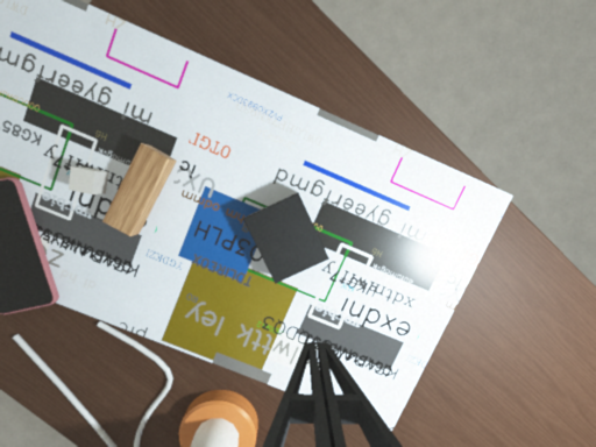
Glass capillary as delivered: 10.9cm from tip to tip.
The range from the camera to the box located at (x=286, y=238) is 32.3cm.
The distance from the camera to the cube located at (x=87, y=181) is 31.7cm.
